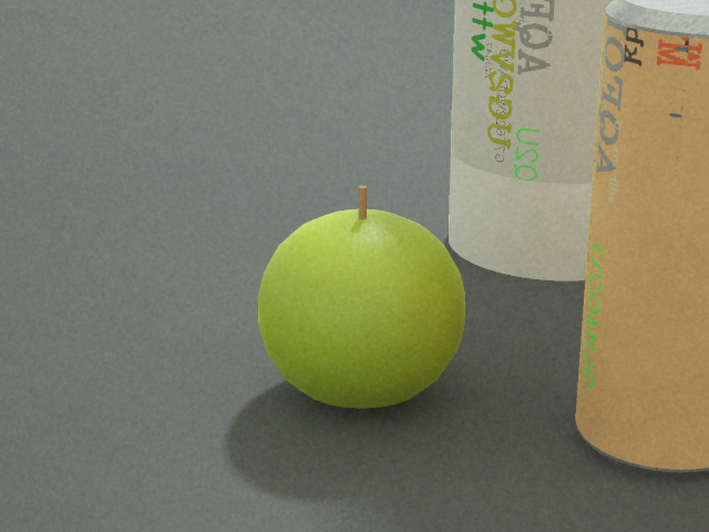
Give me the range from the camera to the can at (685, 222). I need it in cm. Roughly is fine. 35 cm
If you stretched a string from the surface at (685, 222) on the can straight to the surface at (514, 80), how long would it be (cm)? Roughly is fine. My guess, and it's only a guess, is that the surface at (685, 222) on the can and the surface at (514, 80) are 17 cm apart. 16 cm
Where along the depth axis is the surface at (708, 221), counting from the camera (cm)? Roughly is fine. 35 cm
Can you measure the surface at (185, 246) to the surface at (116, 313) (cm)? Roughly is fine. 7 cm
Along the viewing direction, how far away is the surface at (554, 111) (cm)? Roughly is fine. 50 cm
